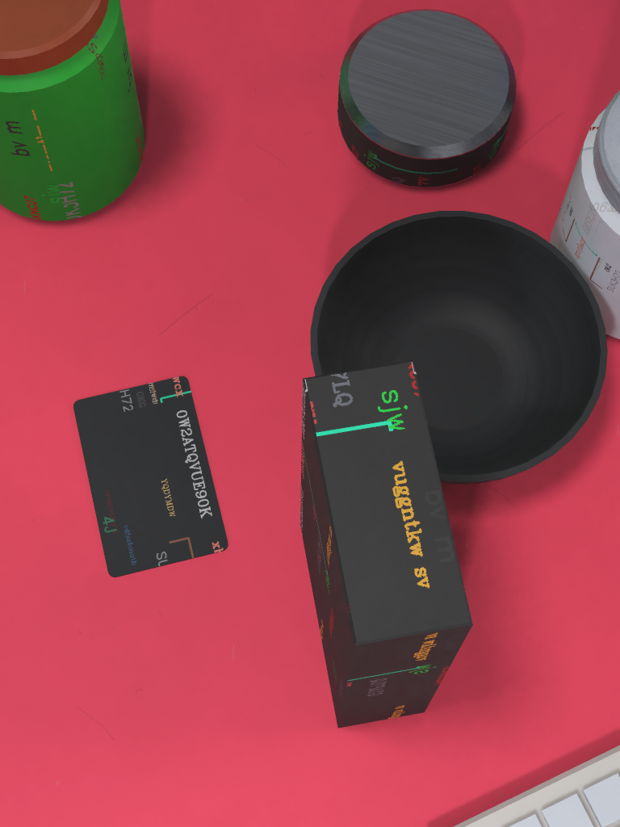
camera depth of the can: 0.652 m
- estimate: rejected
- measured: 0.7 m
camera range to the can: 0.7 m
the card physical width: 0.058 m
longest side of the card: 0.092 m
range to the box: 0.465 m
